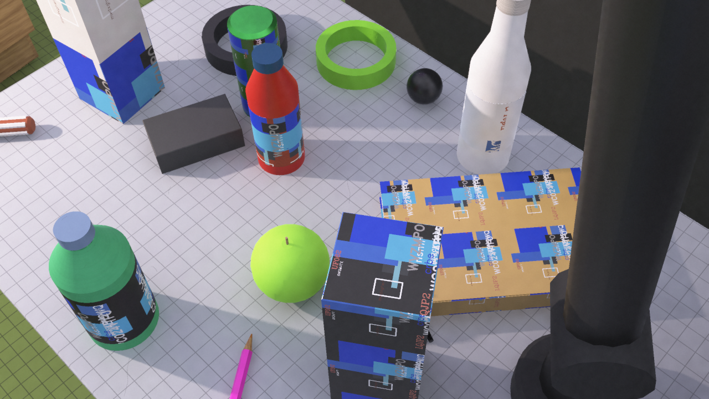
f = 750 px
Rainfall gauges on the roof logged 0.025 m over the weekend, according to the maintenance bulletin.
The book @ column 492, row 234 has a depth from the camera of 0.76 m.
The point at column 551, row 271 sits 0.74 m from the camera.
